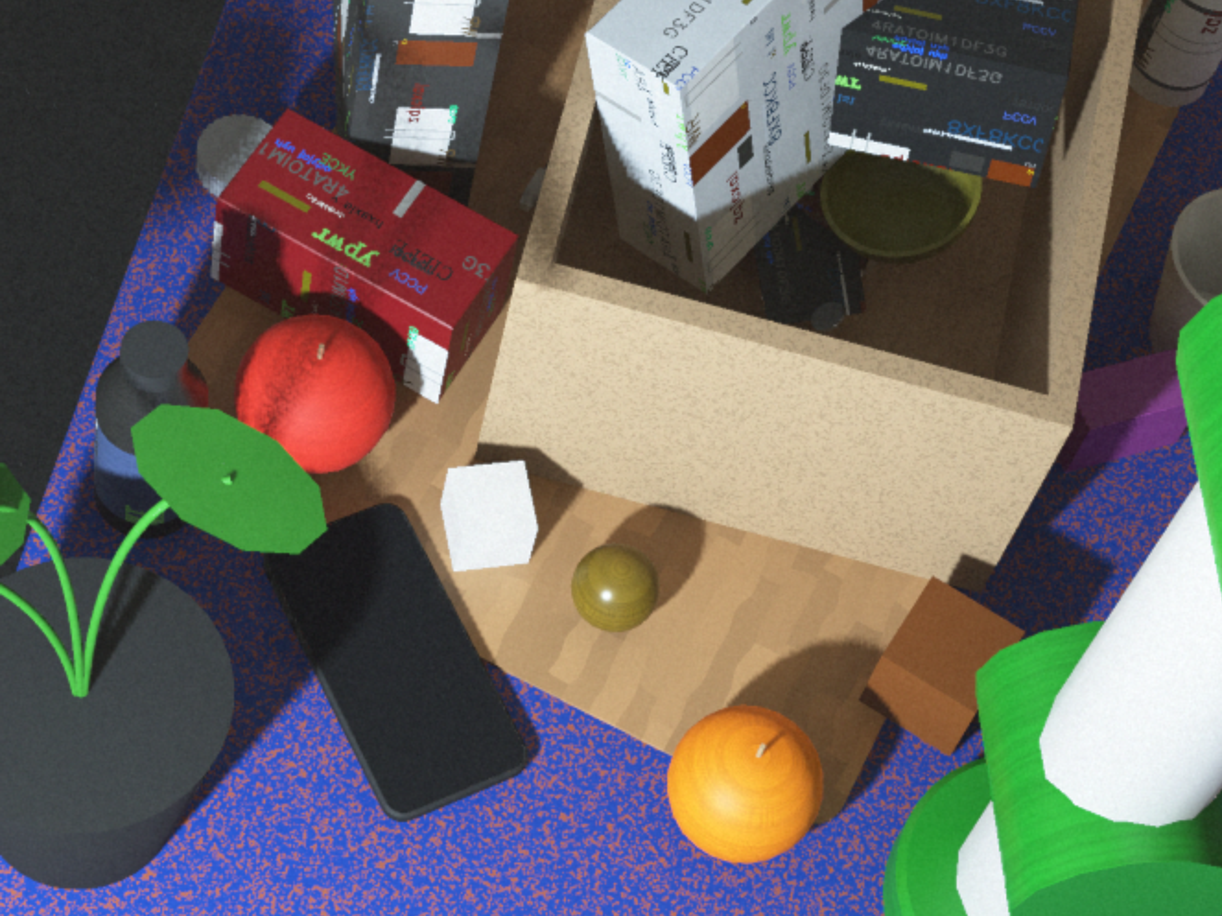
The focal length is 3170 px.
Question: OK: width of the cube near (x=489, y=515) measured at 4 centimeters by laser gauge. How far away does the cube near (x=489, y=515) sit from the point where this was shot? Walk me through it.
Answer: Actual span ≈ 4.0 cm (given)
Edge pixels: (444, 520), (532, 510)
Span in pixels = √((532 − 444)² + (520 − 510)²) = 89 px
Distance = focal length × actual span ÷ span in pixels = 3170 × 4.0 ÷ 89 = 142.5 cm
